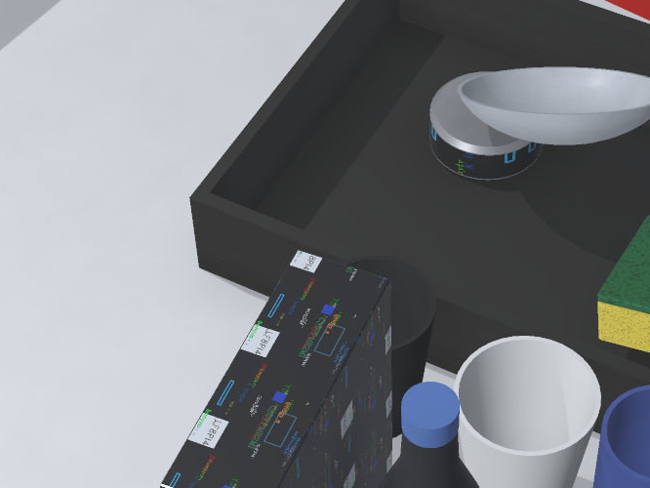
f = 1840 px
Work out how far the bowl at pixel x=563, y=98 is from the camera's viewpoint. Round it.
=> Approximately 53 inches.
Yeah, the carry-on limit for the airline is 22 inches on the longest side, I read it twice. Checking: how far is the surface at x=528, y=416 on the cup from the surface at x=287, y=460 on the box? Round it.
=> Approximately 11 inches.
